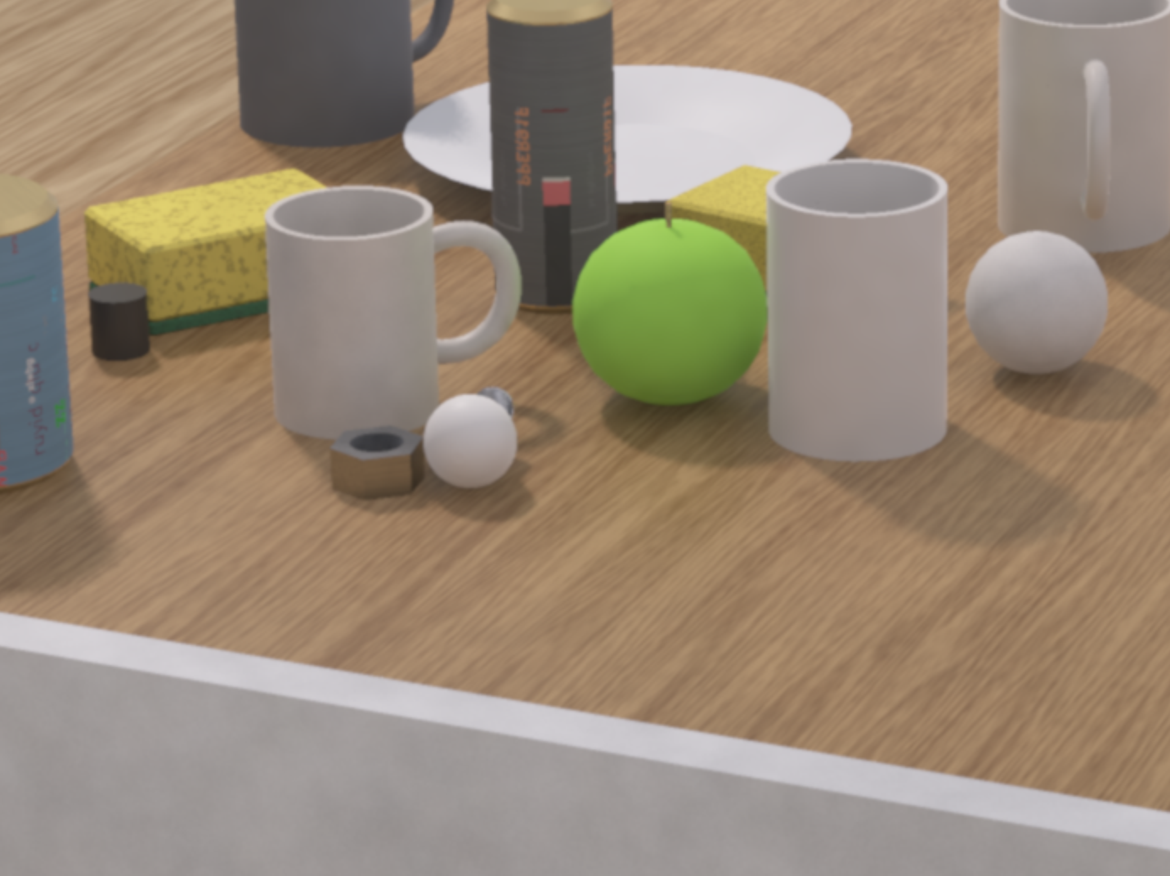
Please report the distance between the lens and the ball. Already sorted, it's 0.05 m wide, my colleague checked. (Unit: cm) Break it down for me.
True size ≈ 5.0 cm, as given
Edge pixels: (966, 302), (1106, 302)
Apparent size = 1106 − 966 = 140 px
Focal length ≈ 4750 px
Depth = focal length × true size ÷ apparent size = 4750 × 5.0 ÷ 140 = 169.6 cm
